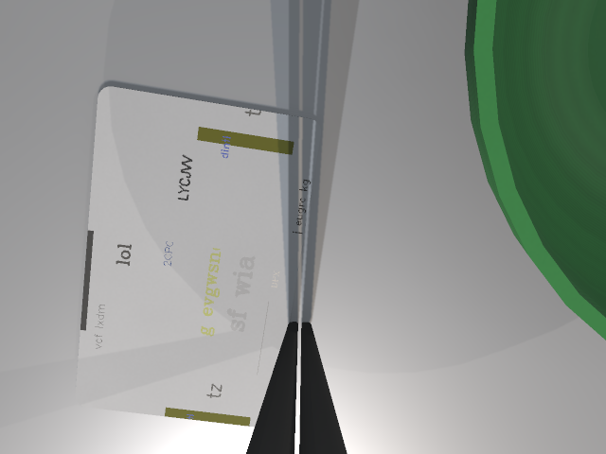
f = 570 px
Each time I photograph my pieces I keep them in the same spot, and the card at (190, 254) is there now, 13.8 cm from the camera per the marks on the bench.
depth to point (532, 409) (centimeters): 15.3
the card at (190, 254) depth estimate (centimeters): 13.8
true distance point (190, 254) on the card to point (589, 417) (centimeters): 11.5
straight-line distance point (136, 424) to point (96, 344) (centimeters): 2.5
